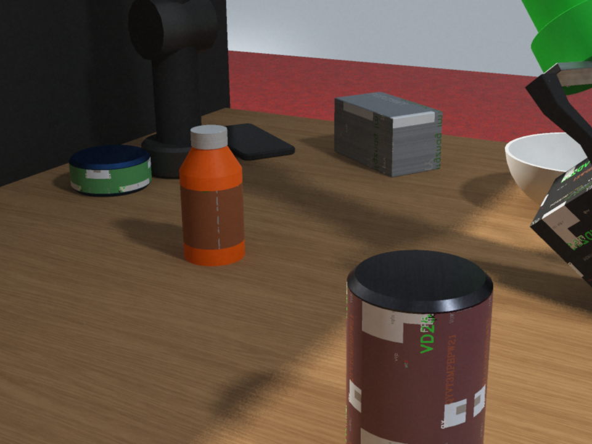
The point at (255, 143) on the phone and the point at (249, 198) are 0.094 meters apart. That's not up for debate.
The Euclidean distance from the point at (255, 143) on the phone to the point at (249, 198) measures 0.094 meters.
